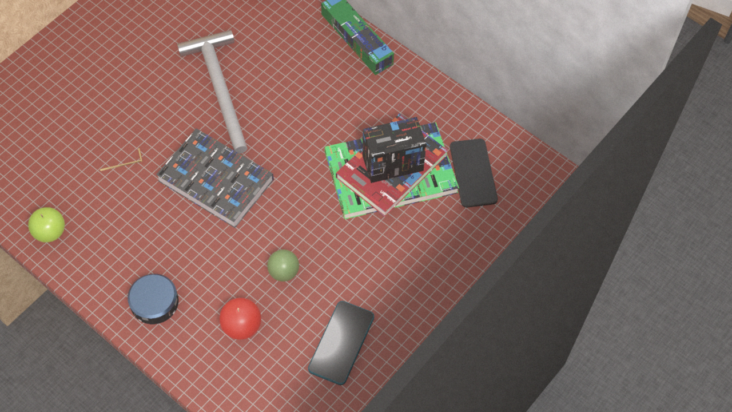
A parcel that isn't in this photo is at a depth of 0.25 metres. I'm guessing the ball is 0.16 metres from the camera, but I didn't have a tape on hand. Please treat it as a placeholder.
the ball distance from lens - 2 metres
